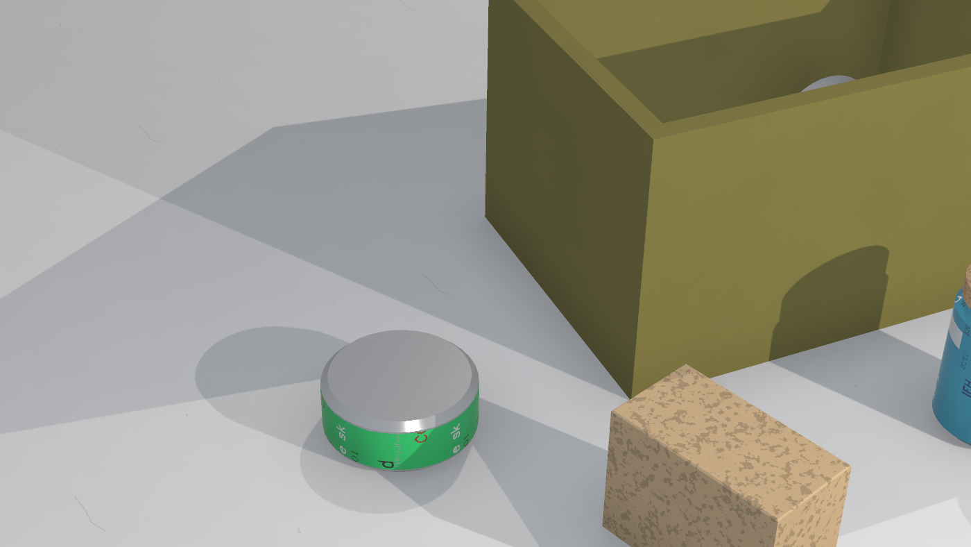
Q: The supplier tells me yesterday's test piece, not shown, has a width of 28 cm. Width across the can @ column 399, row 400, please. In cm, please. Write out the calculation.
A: Depth ~ 87.3 cm
Edges: (321, 400), (478, 400)
Size in pixels = 478 - 321 = 157 px
Focal length ~ 1660 px
Physical size = depth * size in pixels / focal length = 87.3 * 157 / 1660 = 8.3 cm
